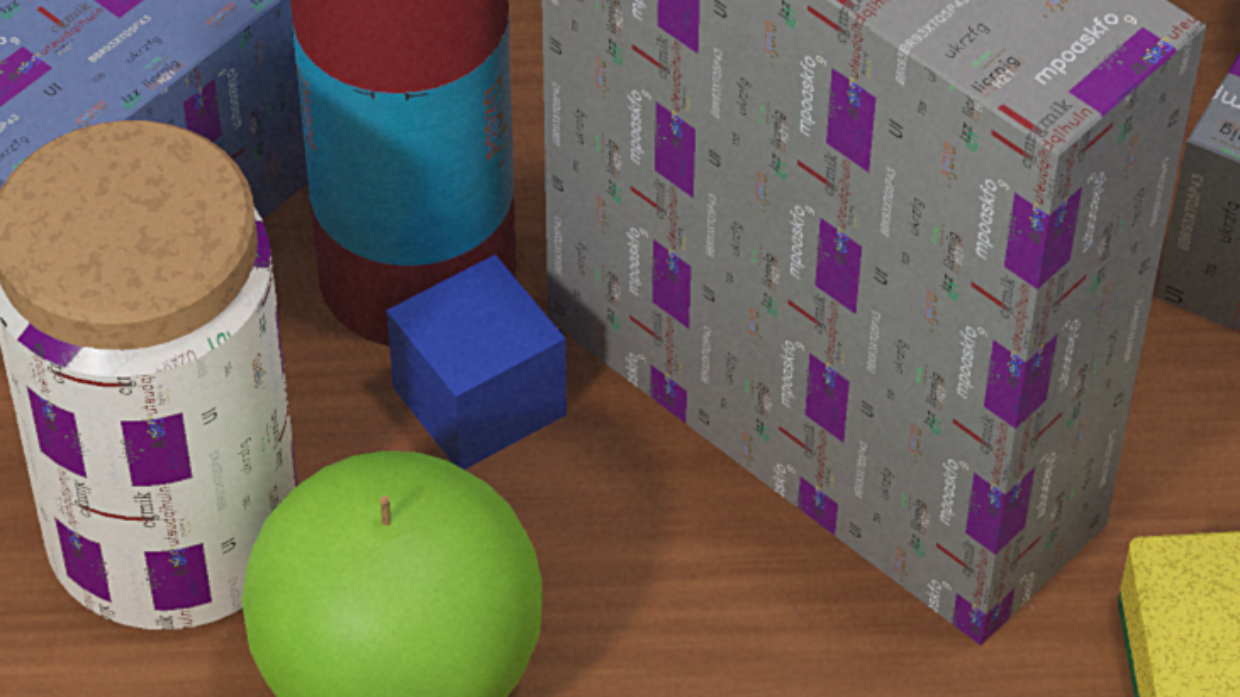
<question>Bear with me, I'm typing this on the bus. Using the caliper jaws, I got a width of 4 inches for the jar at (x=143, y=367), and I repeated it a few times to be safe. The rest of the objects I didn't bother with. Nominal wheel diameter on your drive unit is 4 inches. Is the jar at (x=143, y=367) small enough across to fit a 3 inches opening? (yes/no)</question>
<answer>no</answer>
